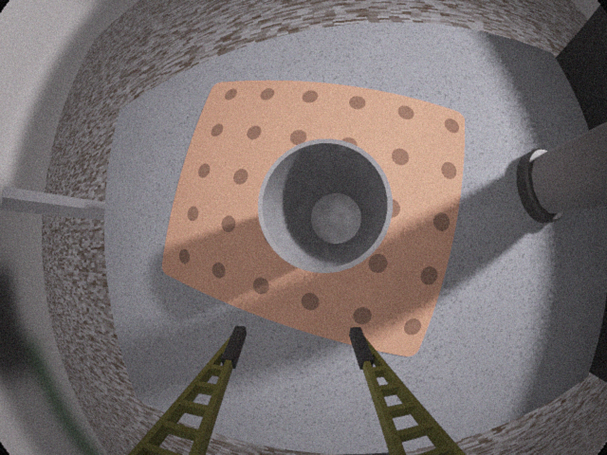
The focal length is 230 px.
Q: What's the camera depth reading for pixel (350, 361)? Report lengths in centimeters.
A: 21.8
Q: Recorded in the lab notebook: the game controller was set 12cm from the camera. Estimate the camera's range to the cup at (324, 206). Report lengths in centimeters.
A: 22.8
